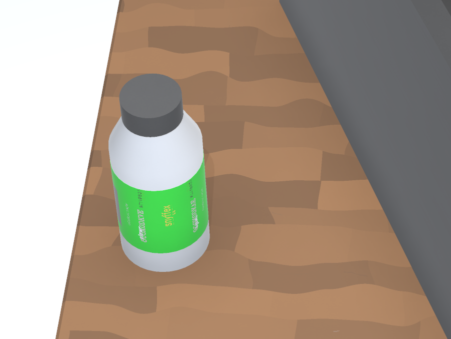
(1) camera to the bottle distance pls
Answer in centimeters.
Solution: 86.5
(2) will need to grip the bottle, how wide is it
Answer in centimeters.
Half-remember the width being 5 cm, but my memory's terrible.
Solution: 4.6
